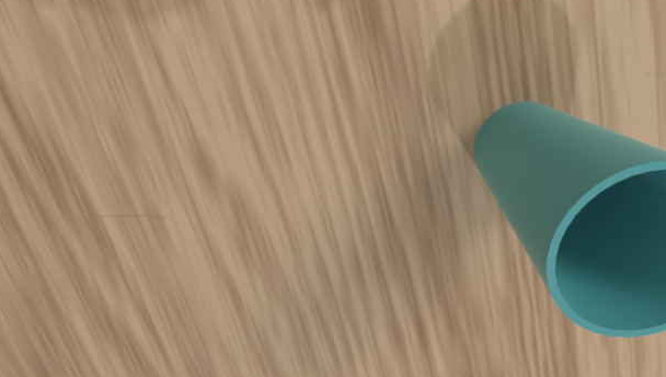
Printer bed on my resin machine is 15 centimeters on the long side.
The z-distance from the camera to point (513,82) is 29 centimeters.
